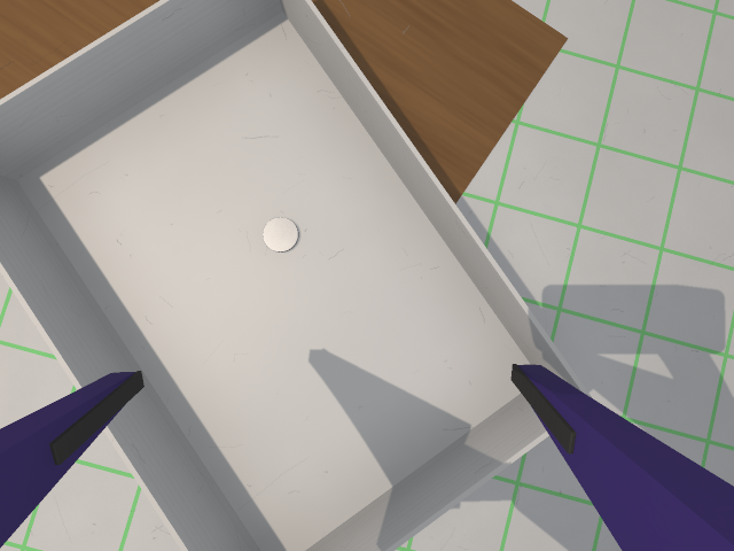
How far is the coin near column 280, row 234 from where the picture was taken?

~0.18m

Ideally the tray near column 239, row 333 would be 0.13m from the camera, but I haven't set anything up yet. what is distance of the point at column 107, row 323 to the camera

~0.18m

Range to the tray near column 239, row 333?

~0.18m

